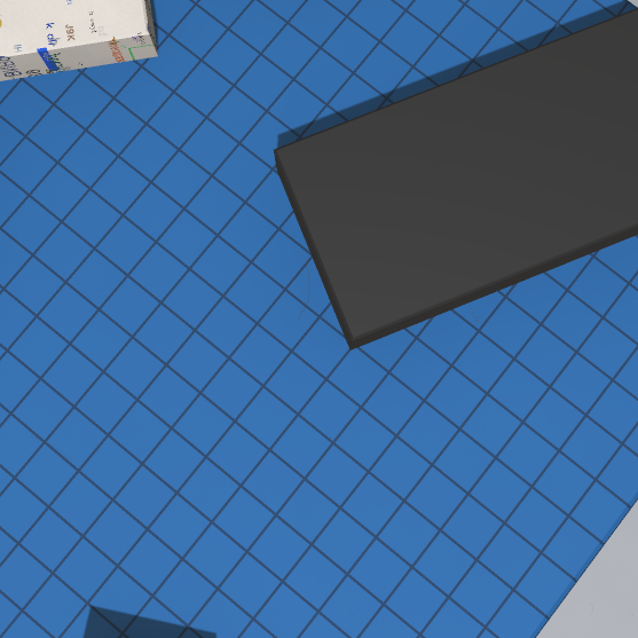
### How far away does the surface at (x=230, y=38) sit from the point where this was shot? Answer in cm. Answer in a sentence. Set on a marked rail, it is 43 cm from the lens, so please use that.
No need to estimate: it's 43 cm.

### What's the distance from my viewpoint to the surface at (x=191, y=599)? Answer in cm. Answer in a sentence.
That's 40.6 cm.

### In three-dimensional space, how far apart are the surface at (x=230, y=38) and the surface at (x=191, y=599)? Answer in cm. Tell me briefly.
Straight line: 18.7 cm.

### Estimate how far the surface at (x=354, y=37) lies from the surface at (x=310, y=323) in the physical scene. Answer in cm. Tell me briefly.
Straight line: 10.1 cm.

